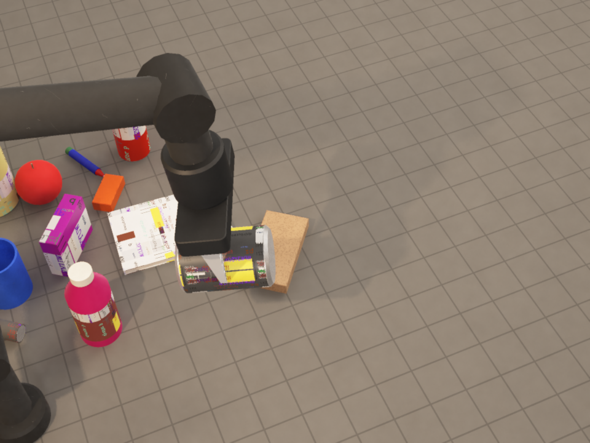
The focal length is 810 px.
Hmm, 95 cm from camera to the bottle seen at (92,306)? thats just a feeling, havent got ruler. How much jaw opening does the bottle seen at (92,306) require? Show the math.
Distance from the camera ~ 105.9 cm
Opposite edges: (70, 311), (112, 296)
Span in pixels = sqrt((112 - 70)**2 + (311 - 296)**2) = 45 px
Real span = distance from the camera * span in pixels / focal length = 105.9 * 45 / 810 = 5.9 cm
